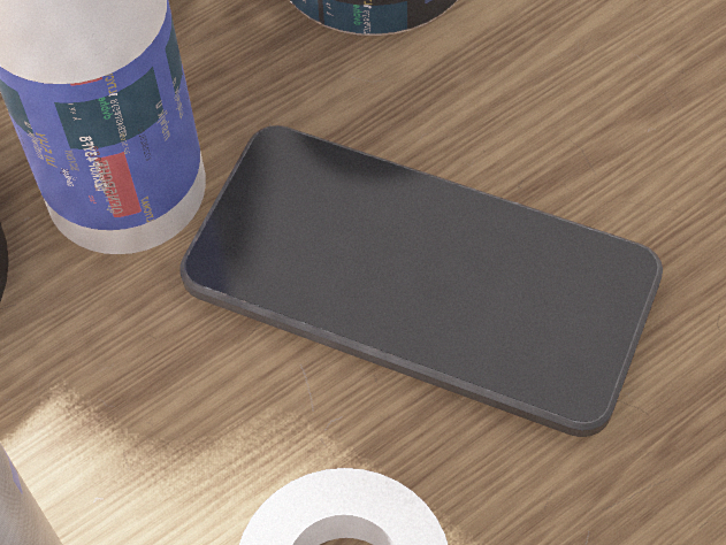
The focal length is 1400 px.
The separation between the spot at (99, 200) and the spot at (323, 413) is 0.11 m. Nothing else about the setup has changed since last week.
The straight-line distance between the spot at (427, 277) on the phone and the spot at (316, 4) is 0.13 m.
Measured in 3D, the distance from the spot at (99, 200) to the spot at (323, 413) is 0.11 m.
